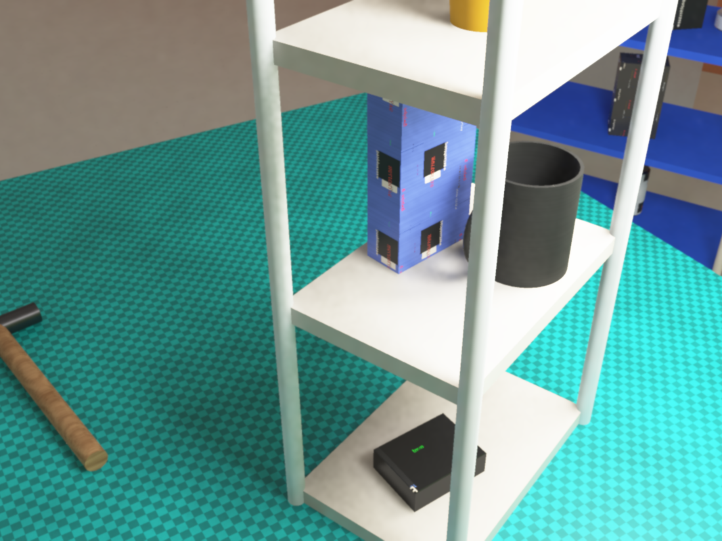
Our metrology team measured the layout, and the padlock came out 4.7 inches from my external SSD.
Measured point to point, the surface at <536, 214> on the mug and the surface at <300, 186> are 28.9 inches apart.
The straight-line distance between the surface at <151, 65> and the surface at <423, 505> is 122 inches.
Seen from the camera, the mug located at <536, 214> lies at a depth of 26.8 inches.
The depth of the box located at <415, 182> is 27.6 inches.
